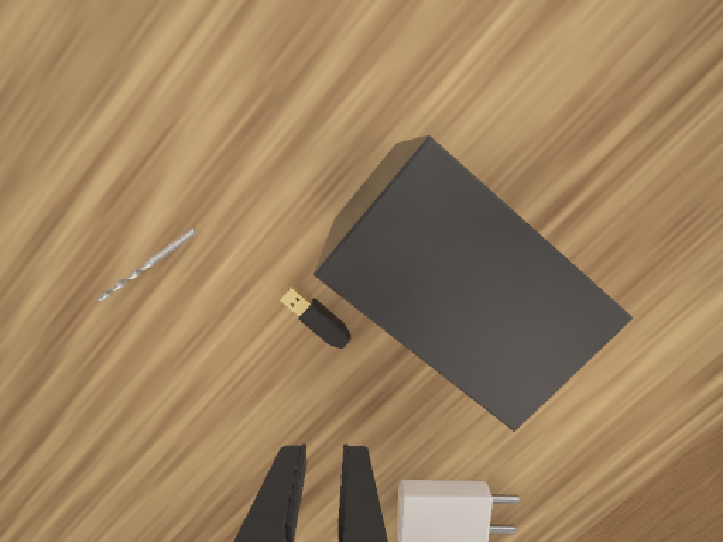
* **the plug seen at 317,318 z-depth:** 0.203 meters.
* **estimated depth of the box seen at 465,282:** 0.111 meters.
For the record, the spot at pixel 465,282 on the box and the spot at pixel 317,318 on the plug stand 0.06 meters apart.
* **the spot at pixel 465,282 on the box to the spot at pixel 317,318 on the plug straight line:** 0.06 meters.
